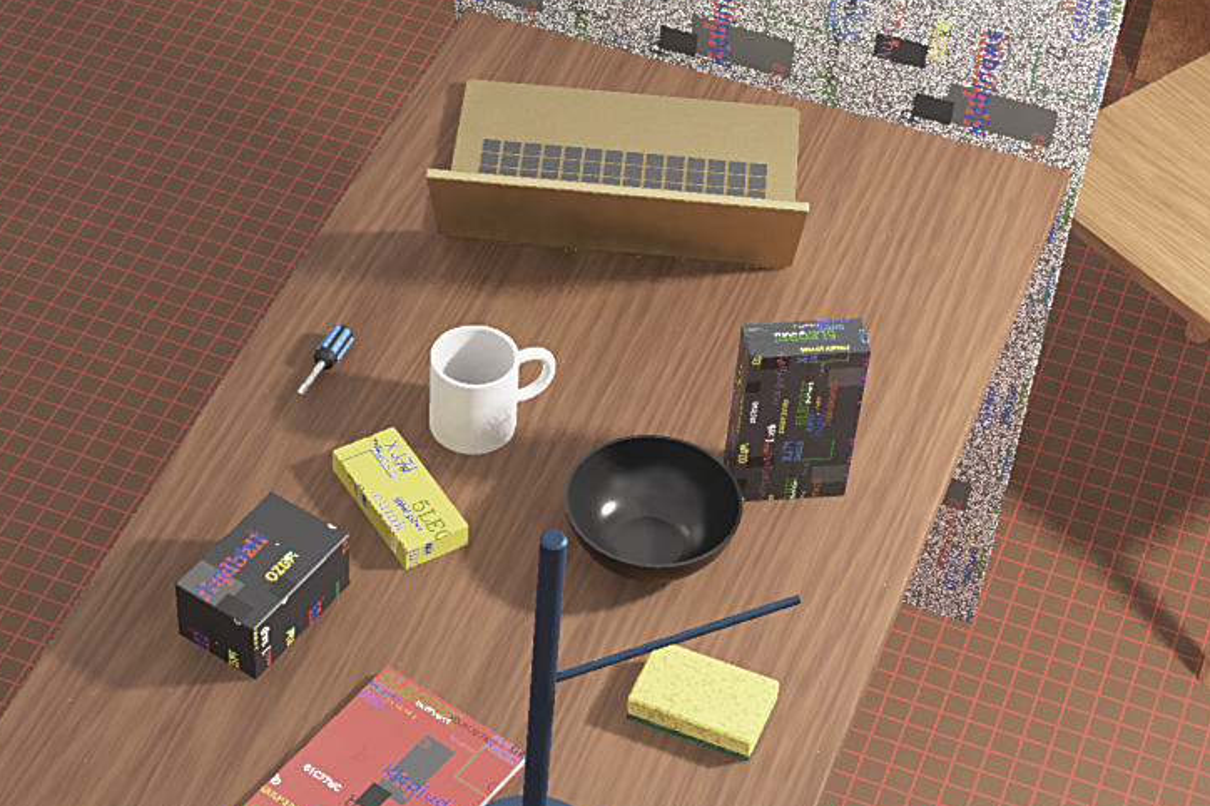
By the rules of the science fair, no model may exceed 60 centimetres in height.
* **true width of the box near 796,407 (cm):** 11
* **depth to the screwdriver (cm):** 244
